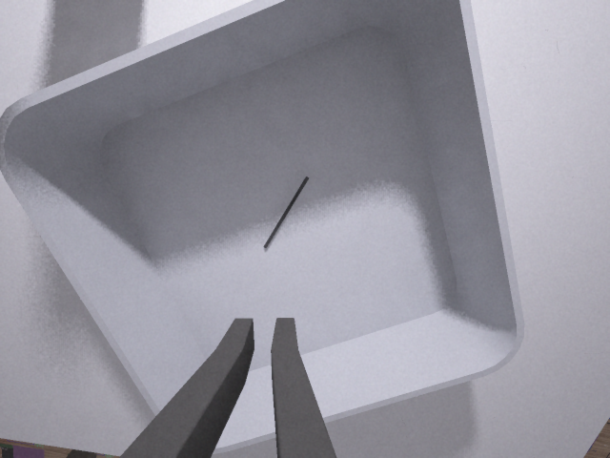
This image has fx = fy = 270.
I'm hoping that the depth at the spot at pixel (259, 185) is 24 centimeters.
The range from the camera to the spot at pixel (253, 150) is 22.2 centimeters.
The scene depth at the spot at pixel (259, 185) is 23 centimeters.
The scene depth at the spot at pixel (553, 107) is 22 centimeters.
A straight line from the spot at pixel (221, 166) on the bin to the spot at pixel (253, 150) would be 3 centimeters long.
